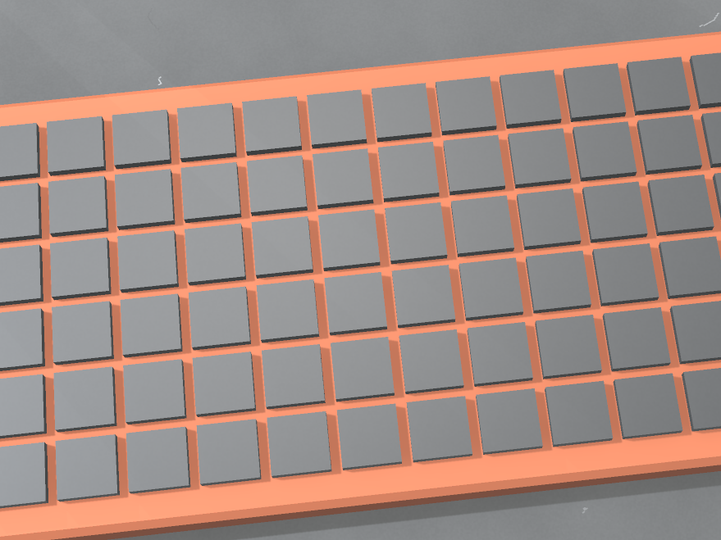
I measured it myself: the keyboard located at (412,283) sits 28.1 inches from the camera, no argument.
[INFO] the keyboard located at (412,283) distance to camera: 28.1 inches
